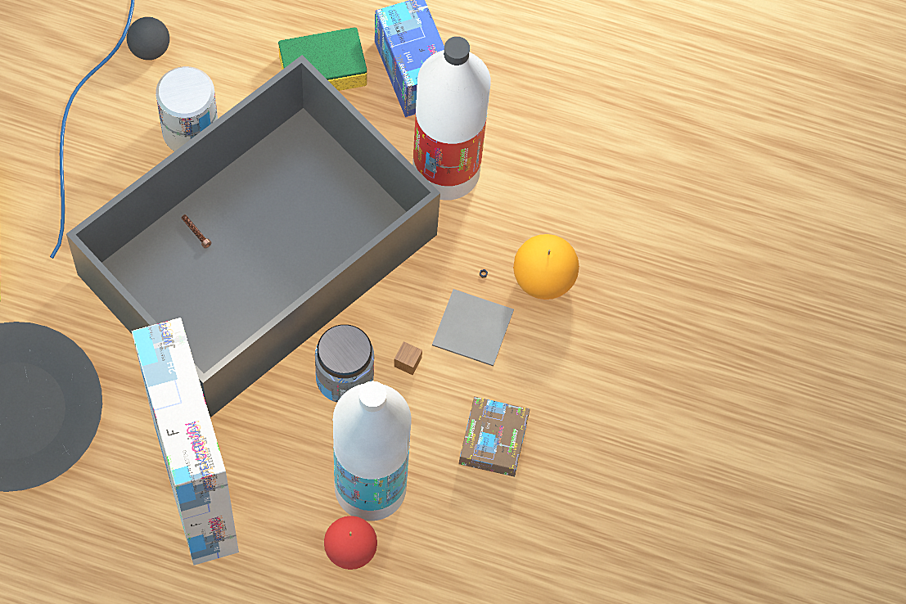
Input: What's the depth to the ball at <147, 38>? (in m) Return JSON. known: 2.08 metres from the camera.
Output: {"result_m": 2.08}
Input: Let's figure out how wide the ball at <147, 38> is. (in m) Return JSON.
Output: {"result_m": 0.04}
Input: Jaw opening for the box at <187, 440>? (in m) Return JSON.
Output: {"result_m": 0.04}
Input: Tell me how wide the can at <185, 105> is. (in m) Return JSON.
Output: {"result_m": 0.05}
